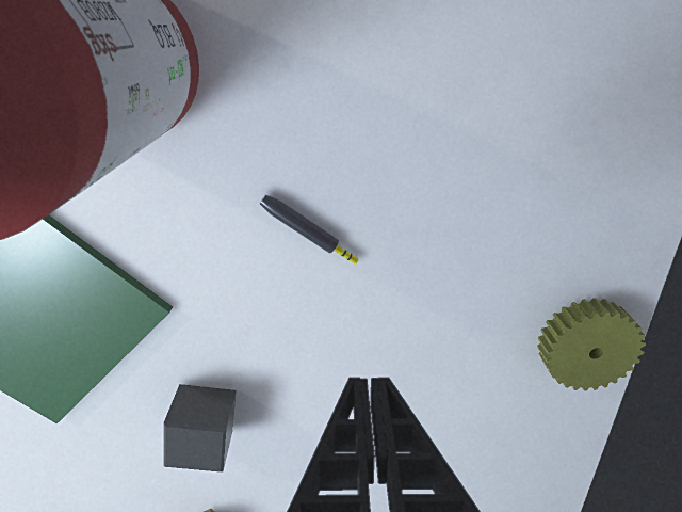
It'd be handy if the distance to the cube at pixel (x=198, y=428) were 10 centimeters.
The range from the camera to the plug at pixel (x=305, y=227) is 22.7 centimeters.
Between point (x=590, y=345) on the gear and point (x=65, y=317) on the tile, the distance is 26.9 centimeters.
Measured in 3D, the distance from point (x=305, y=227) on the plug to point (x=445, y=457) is 17.8 centimeters.
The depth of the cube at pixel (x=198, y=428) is 24.9 centimeters.
